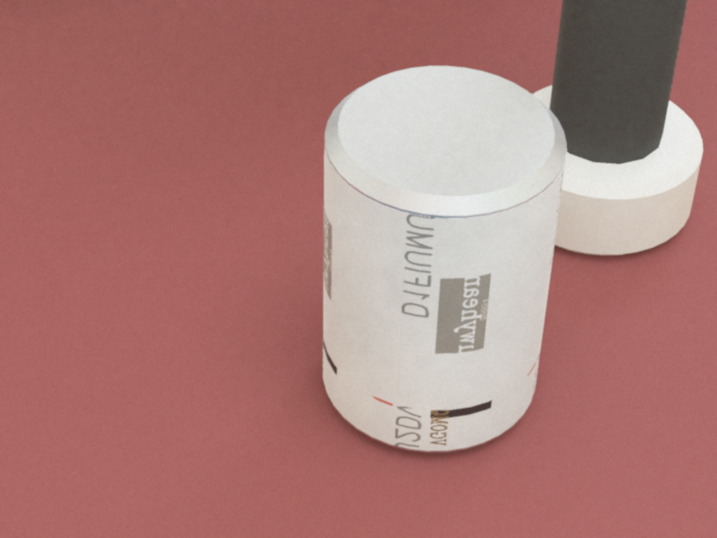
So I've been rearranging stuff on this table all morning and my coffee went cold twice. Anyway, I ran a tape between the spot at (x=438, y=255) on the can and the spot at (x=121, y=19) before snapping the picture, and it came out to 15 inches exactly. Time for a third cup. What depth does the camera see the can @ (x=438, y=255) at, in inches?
23.1 inches.
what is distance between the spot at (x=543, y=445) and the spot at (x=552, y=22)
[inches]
12.7 inches.
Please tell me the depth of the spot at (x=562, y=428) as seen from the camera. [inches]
26.7 inches.
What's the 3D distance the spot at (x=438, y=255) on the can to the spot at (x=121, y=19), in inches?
15 inches.
